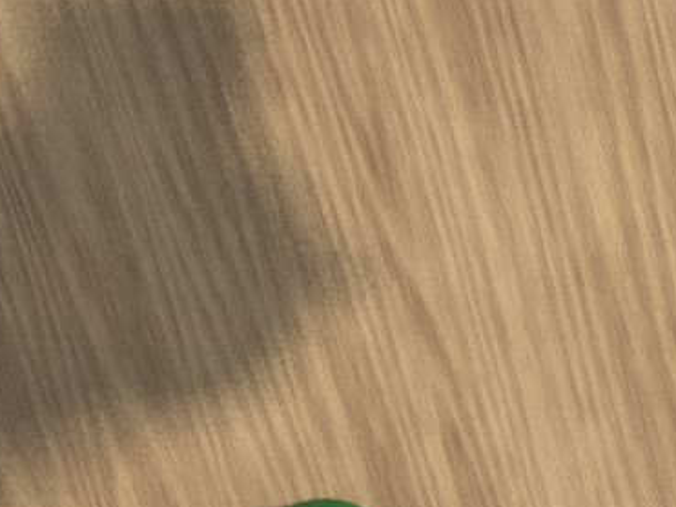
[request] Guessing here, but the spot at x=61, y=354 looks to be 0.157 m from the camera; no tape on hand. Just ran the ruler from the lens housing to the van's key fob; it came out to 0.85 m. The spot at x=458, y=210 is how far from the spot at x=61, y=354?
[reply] Somewhere around 0.134 m.
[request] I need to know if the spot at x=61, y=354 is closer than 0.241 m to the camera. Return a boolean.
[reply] False
